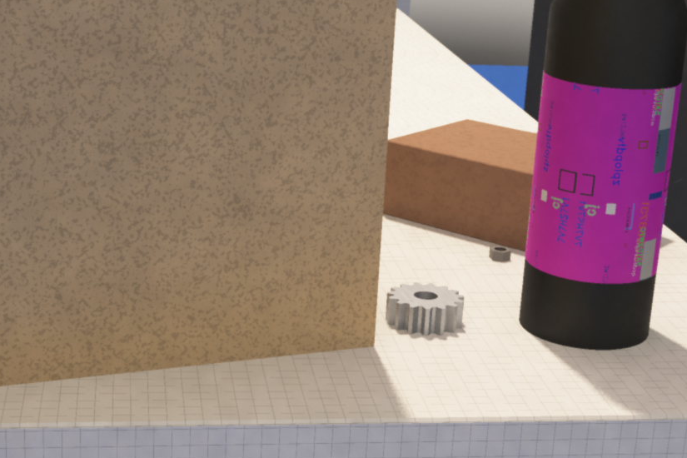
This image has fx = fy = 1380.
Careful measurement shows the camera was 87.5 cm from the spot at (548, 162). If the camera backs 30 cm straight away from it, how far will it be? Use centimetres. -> 117.5 cm
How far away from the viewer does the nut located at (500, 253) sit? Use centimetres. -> 104.9 cm
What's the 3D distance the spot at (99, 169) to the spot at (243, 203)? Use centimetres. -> 8.9 cm
